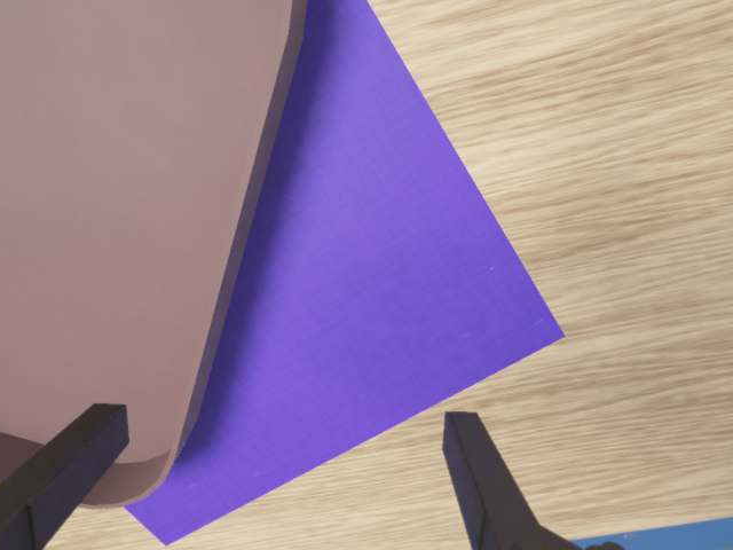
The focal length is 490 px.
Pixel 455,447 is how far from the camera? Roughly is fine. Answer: 5in
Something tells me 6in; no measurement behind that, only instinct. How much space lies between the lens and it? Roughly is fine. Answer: 5in
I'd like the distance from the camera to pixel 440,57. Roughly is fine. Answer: 8in
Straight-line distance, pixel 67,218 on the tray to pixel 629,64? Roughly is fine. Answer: 11in
